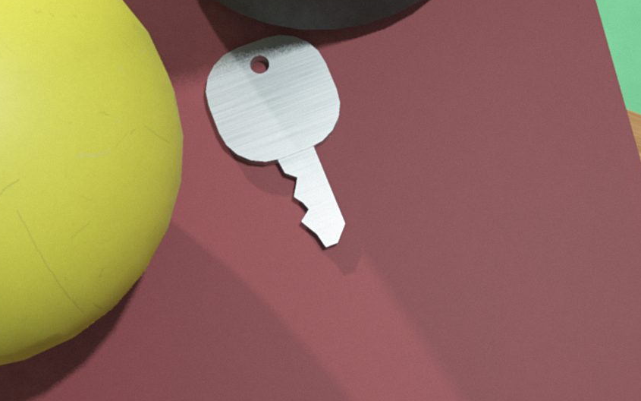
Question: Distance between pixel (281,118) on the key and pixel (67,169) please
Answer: around 7 cm

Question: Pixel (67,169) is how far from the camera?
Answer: around 15 cm

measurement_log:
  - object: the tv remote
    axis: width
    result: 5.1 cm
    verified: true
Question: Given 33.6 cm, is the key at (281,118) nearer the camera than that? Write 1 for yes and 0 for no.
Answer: 1

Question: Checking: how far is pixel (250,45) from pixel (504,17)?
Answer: around 5.4 cm

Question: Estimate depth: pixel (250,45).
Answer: around 21.7 cm

